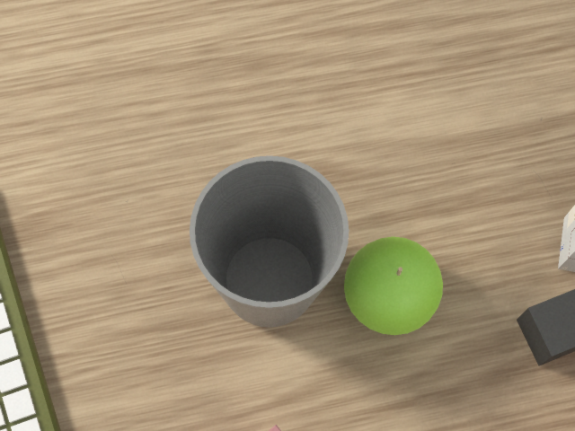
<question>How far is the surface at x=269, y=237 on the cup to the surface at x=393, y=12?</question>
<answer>19.1 centimetres</answer>
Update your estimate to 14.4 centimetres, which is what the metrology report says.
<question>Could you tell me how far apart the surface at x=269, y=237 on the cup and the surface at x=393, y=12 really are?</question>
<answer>14.4 centimetres</answer>
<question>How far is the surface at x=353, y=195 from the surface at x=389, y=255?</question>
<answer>6.1 centimetres</answer>
